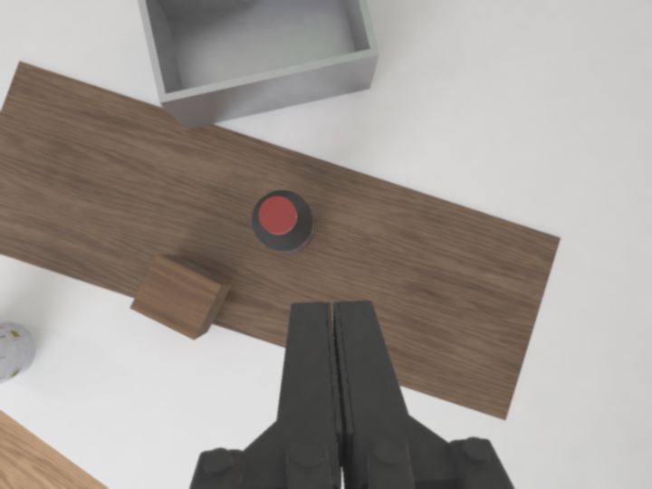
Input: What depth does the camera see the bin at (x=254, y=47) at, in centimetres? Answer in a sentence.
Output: The range from the camera to the bin at (x=254, y=47) is 51.5 centimetres.
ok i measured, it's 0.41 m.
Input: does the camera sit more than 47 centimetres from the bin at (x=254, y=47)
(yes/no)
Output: No.
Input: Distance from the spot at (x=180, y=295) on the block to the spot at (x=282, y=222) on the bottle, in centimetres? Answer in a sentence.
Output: Between the spot at (x=282, y=222) on the bottle and the spot at (x=180, y=295) on the block, the distance is 12.1 centimetres.
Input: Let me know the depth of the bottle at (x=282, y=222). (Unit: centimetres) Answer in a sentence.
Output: The range from the camera to the bottle at (x=282, y=222) is 29.2 centimetres.
